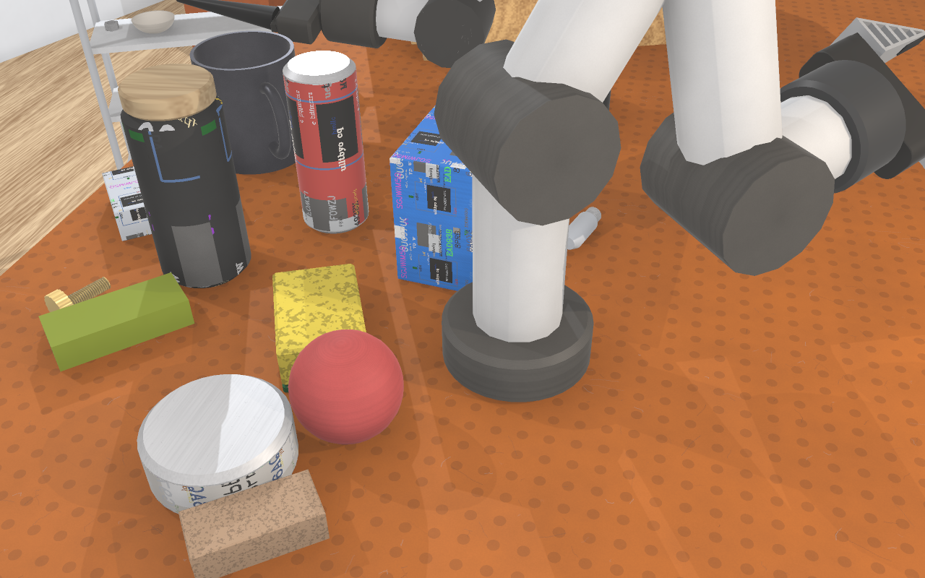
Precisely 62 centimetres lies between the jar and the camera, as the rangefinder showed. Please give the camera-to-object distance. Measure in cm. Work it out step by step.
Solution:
Depth = 62.0 cm (as stated)
No estimate is needed, so the answer is 62.0 cm.
